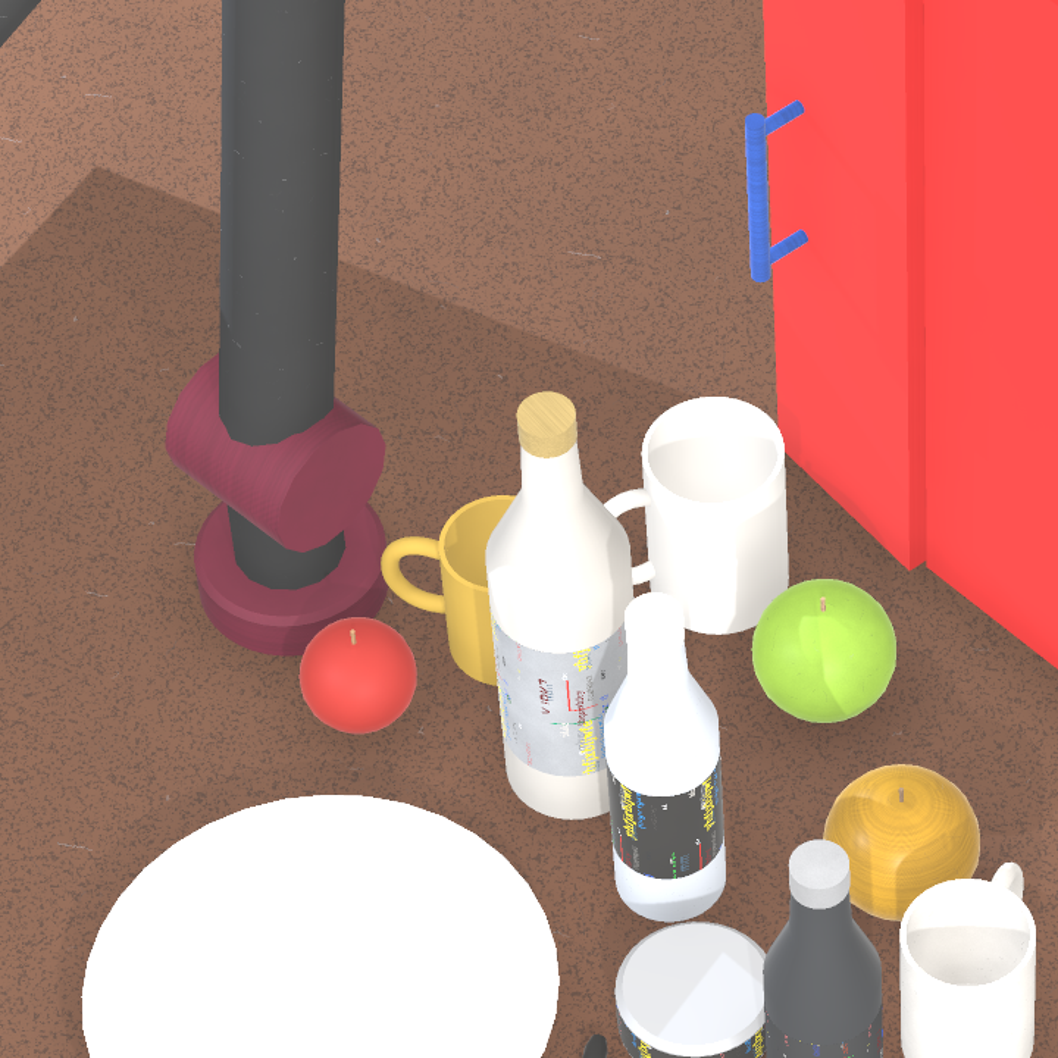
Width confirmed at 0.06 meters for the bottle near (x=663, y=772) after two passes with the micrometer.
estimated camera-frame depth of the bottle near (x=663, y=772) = 3.13 meters.
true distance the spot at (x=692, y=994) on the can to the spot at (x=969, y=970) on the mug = 0.15 meters.
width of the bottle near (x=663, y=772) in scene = 0.06 meters.
